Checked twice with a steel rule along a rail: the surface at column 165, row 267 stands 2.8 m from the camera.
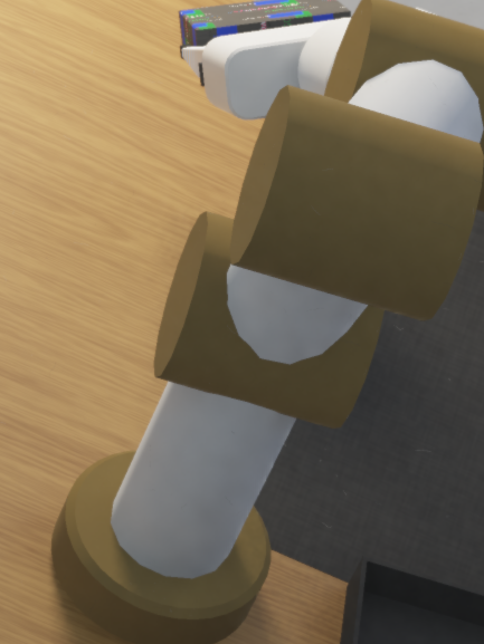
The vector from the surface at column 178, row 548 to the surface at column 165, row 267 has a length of 0.3 m.
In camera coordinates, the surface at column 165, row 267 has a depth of 2.8 m.
